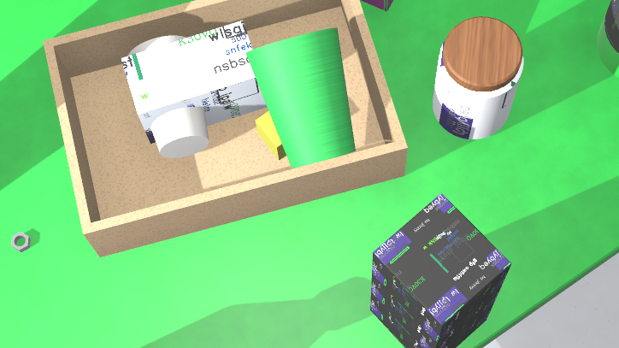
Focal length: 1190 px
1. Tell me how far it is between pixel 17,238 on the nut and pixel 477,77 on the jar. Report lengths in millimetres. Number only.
458
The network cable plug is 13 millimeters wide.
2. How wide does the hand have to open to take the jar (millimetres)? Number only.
71
